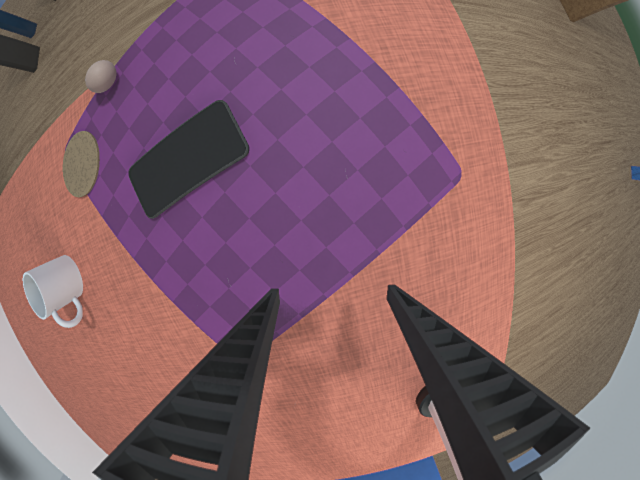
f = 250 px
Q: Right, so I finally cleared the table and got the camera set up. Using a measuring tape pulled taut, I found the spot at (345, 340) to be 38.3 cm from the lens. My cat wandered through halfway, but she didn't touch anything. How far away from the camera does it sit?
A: 38.3 cm.
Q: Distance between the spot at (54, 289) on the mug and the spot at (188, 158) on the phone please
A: 37.1 cm.
